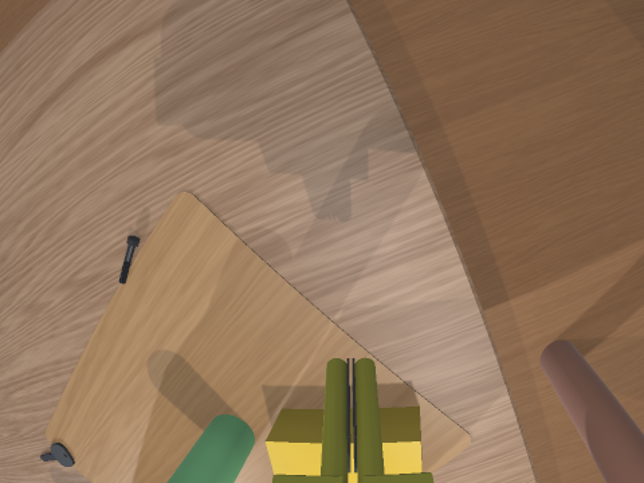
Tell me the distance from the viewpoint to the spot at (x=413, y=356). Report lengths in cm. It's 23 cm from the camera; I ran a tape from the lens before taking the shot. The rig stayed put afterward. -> 23 cm
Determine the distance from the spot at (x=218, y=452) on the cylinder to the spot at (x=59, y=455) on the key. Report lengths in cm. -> approx. 23 cm
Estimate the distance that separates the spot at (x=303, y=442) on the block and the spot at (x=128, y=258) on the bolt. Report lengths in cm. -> approx. 15 cm
